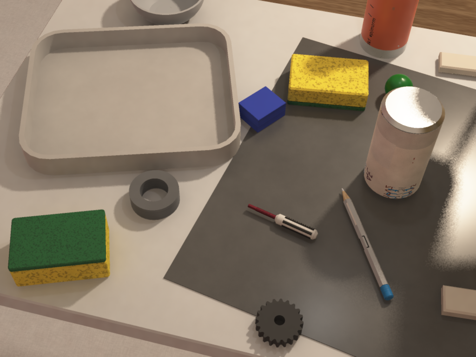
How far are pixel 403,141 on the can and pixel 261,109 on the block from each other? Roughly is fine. Straight line: 20 cm.
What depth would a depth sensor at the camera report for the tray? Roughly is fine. Estimated at 88 cm.
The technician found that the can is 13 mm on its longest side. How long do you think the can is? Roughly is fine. 13 mm can't be right. It looks like about 13 cm.
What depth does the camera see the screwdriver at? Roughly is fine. Roughly 76 cm.
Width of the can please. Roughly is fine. That'd be about 6 cm.
